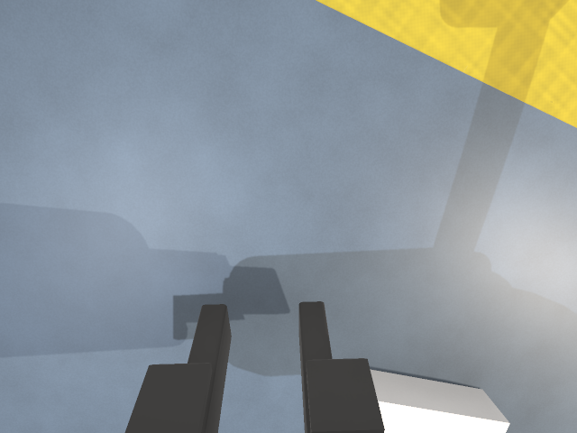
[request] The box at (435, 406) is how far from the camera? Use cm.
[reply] The depth of the box at (435, 406) is 16.1 cm.
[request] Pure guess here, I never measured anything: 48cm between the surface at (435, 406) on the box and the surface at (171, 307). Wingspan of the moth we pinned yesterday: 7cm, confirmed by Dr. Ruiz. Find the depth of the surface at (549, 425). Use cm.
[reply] The surface at (549, 425) has a depth from the camera of 19.3 cm.
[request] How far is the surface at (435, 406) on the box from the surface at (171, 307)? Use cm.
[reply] The surface at (435, 406) on the box and the surface at (171, 307) are 13 cm apart.
